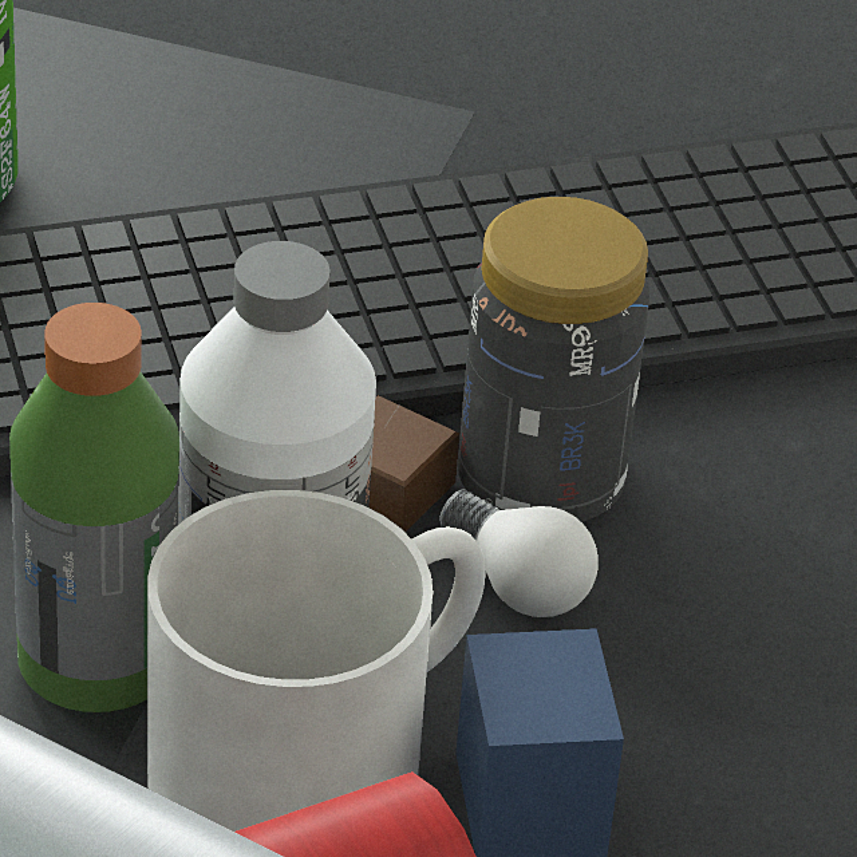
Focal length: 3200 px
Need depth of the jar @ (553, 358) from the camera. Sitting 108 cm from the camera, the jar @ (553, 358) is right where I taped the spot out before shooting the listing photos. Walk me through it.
Depth: about 108.0 cm (as stated)
No estimate is needed, so the answer is 108.0 cm.
